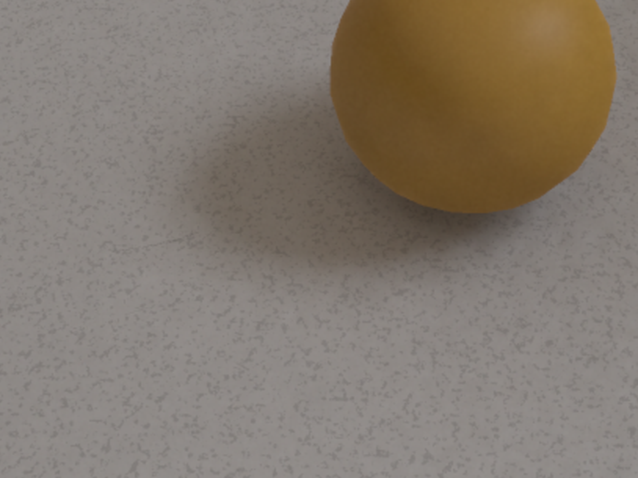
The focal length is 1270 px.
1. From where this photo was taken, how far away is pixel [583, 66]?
285 mm.
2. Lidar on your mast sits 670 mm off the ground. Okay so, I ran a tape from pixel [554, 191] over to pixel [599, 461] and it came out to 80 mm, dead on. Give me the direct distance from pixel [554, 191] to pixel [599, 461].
80 mm.
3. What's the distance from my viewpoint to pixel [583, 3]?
291 mm.
